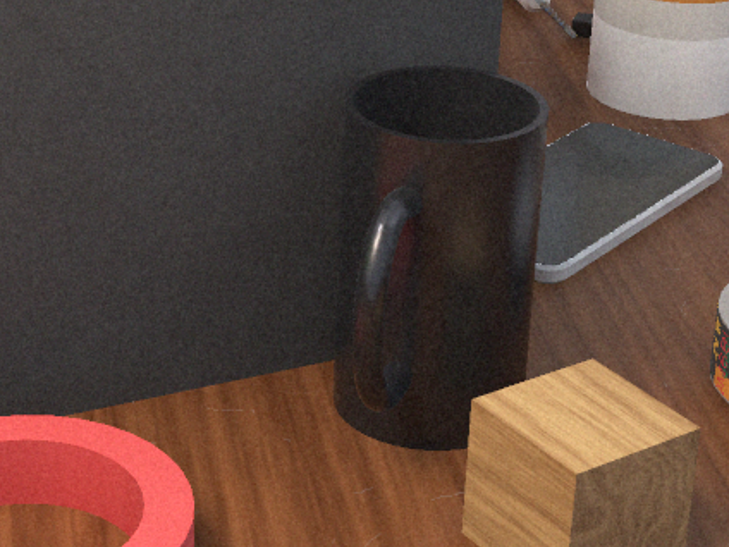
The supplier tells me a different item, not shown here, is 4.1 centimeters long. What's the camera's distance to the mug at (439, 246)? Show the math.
Physical size ≈ 13.1 cm
Endpoints: (427, 450), (448, 67)
Size in the image = sqrt((448 - 427)^2 + (450 - 67)^2) = 384 px
Focal length ≈ 1980 px
Depth = focal length * physical size / size in the image = 1980 * 13.1 / 384 = 67.5 cm
